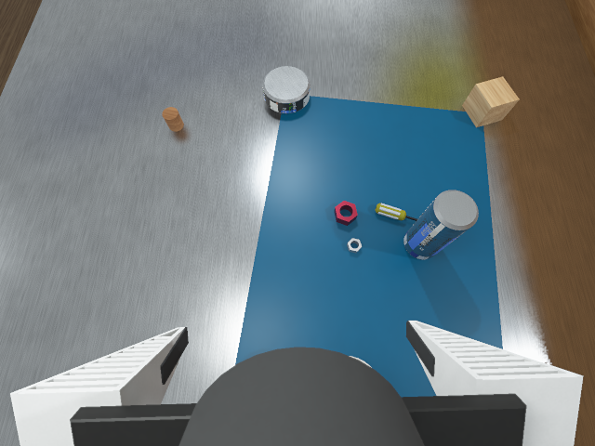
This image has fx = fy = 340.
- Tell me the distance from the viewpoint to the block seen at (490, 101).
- 567 millimeters
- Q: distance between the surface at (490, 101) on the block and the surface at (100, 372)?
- 646 millimeters
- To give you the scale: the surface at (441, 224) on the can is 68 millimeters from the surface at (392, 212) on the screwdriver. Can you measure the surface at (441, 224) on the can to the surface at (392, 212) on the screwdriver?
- 68 millimeters
